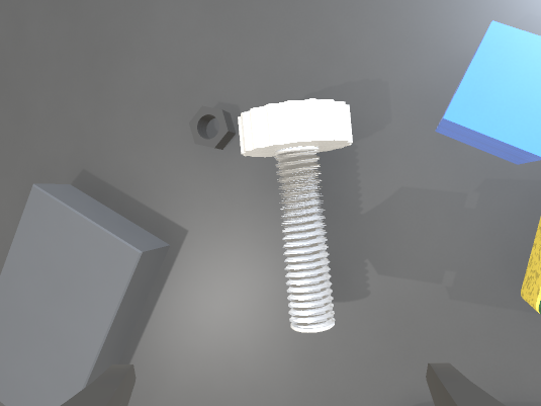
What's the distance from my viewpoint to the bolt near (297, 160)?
16.9 cm
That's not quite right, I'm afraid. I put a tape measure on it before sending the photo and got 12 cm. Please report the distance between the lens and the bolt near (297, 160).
12 cm
